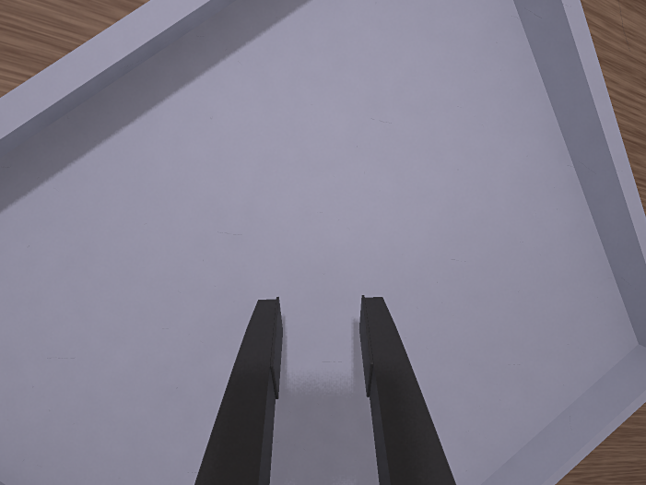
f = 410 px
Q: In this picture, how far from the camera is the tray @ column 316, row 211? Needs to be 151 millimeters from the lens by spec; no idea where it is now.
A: It's roughly 138 millimeters from the lens.
